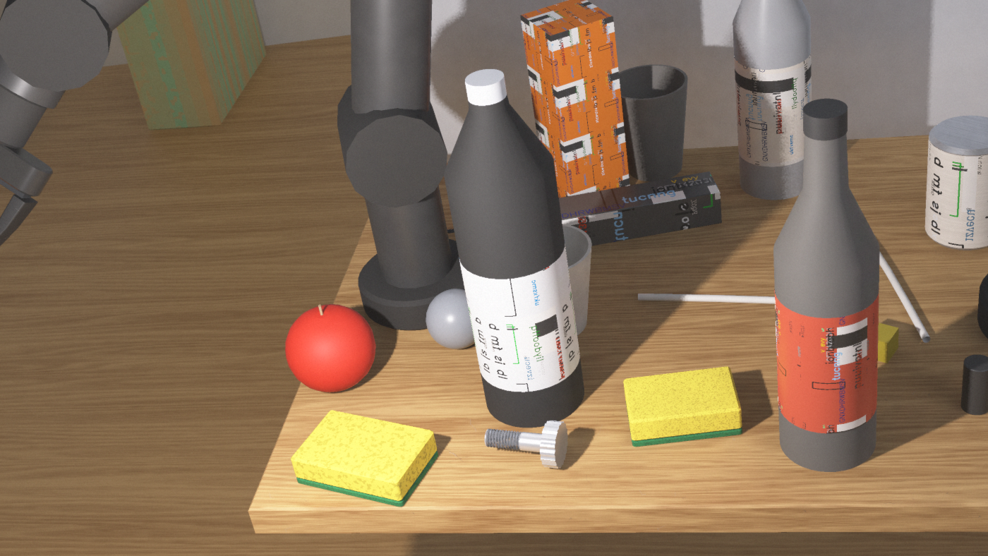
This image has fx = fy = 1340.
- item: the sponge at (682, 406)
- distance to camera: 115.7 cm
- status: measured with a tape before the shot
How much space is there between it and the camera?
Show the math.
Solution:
Depth ≈ 115.7 cm, as given
So the depth is 115.7 cm.
